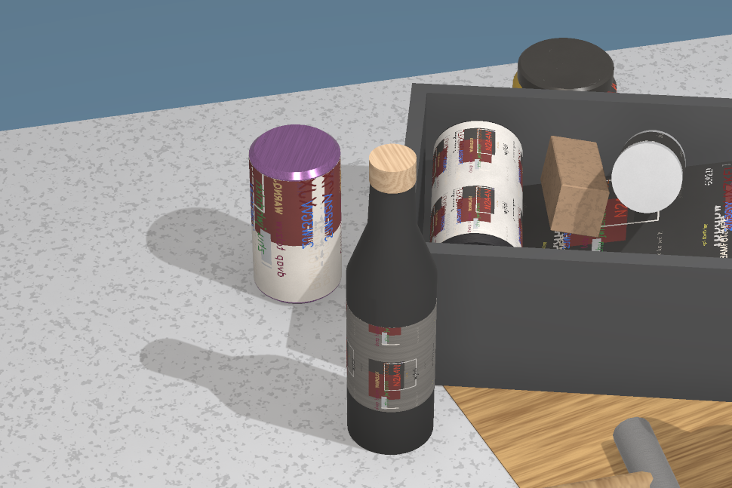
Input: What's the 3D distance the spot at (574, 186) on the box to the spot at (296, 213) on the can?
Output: 0.2 m
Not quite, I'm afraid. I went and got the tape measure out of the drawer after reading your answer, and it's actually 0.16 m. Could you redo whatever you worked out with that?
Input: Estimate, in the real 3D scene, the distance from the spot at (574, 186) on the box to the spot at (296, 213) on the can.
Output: 0.16 m
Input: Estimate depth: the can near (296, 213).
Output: 1.28 m
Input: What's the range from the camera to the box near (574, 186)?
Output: 1.24 m
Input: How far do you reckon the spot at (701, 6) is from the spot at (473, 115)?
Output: 1.53 m
